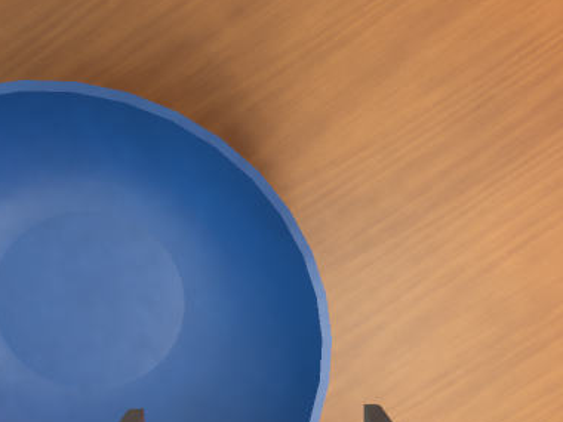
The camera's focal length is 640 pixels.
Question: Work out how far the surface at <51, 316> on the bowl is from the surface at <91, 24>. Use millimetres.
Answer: About 108 millimeters apart.

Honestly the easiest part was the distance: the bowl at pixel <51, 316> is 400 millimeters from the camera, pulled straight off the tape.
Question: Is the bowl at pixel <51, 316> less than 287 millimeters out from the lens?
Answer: no

